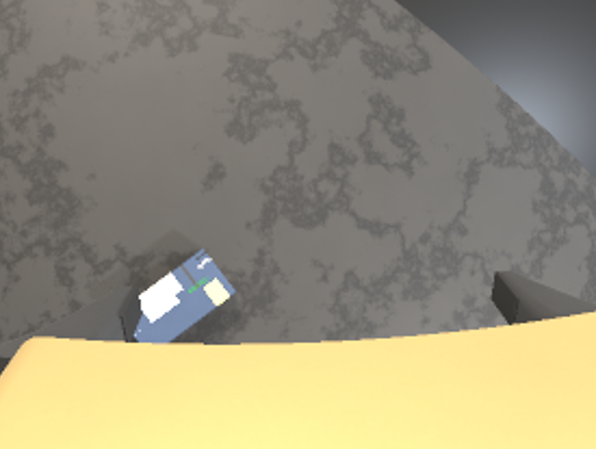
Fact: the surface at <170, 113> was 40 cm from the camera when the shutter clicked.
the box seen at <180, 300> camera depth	37.2 cm
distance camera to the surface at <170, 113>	40 cm
